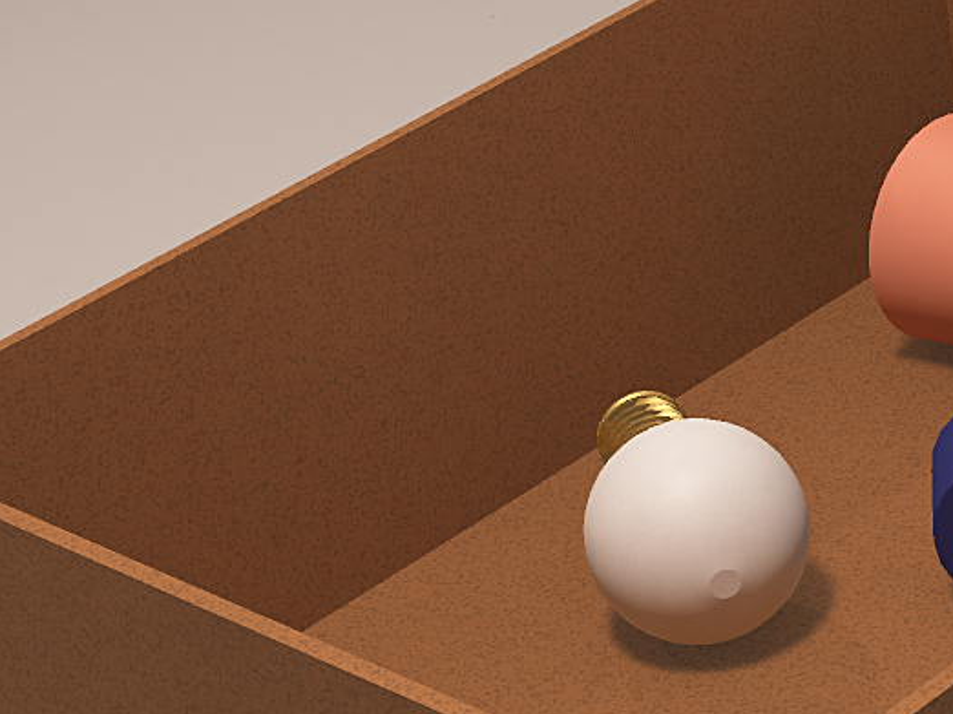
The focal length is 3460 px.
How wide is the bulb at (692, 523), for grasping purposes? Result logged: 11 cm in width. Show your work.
True size ≈ 11.0 cm (your figure)
So the width is 11.0 cm.
